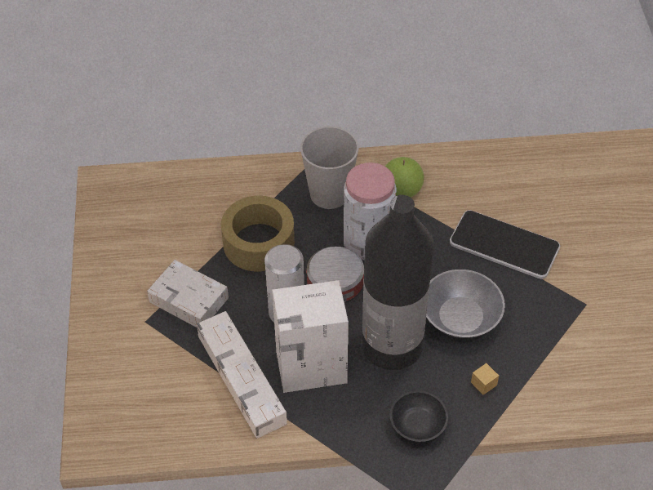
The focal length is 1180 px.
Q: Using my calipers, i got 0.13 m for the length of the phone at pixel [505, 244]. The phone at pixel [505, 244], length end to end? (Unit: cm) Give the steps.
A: Physical size = 13.0 cm (given)
Answer: 13.0 cm
